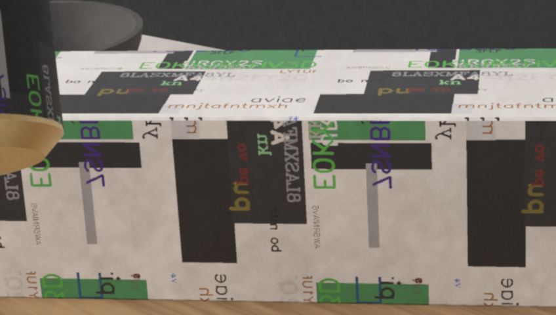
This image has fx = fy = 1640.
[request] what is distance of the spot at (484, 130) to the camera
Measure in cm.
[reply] 49
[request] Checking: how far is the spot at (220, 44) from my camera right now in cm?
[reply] 283
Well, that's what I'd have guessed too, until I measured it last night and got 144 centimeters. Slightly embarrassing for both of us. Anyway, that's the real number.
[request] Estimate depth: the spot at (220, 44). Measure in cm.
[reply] 144
